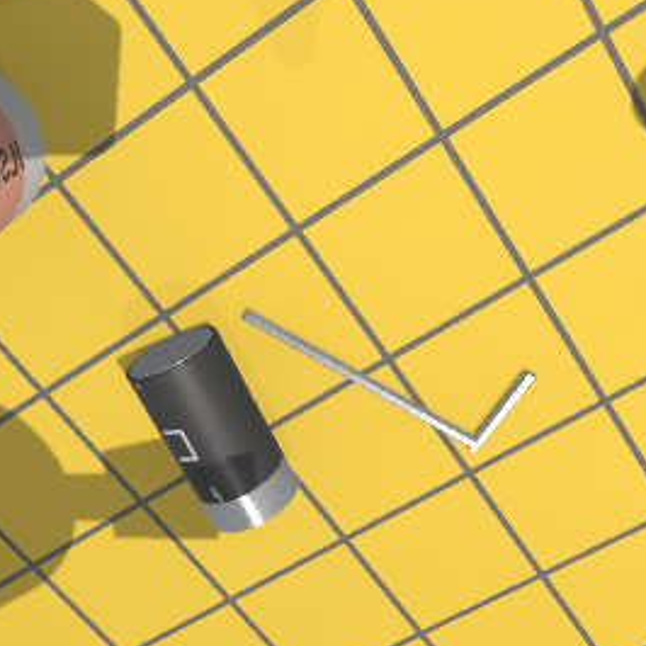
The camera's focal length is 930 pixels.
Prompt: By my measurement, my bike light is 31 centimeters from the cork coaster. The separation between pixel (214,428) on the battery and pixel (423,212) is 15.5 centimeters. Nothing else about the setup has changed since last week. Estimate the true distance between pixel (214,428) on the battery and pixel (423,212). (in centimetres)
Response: 15.5

